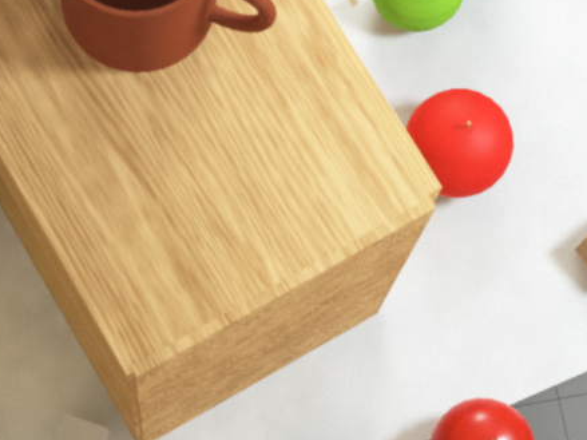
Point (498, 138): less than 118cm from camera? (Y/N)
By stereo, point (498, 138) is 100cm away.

Y

